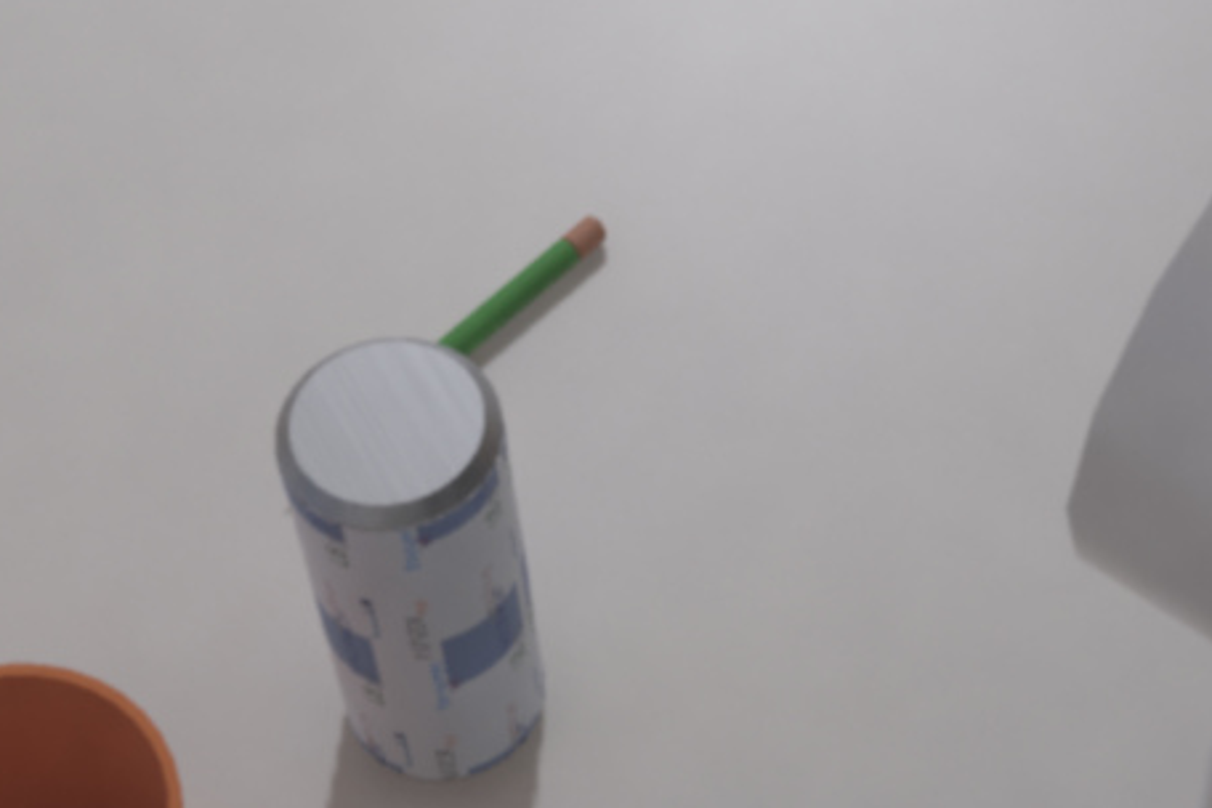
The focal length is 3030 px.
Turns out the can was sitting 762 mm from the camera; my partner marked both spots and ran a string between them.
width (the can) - 55 mm
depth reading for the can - 762 mm
